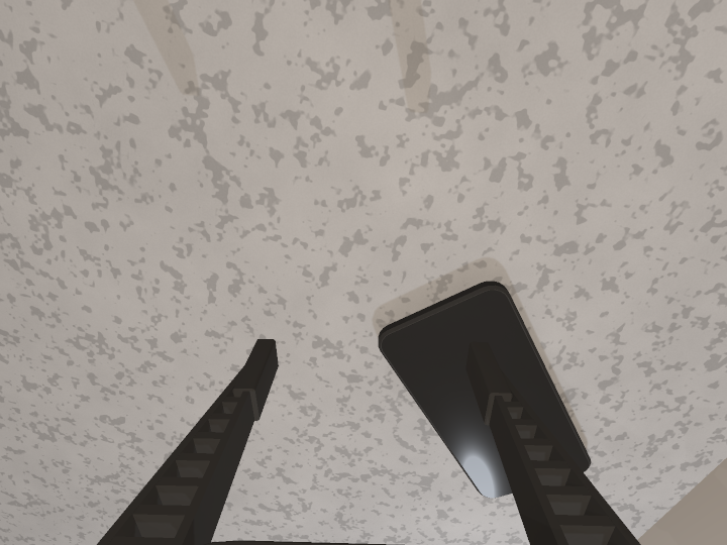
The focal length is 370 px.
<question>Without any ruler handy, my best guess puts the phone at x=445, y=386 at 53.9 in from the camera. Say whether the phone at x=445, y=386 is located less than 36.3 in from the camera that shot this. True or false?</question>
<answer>true</answer>
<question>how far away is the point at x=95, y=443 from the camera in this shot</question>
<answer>about 10.7 in</answer>
